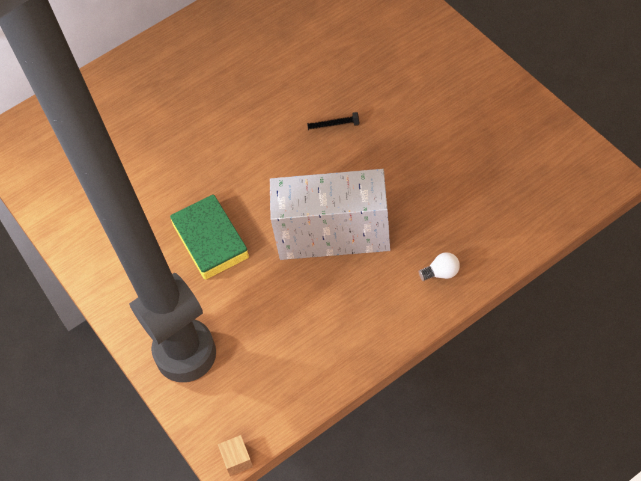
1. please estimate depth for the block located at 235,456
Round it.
Its depth is about 53 inches.
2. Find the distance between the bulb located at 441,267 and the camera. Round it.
The depth is 58 inches.
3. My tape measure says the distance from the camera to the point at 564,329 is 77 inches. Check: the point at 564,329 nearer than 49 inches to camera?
No
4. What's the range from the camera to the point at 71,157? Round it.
40 inches from the camera.
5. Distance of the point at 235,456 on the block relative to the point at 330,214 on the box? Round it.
It comes to 12 inches.
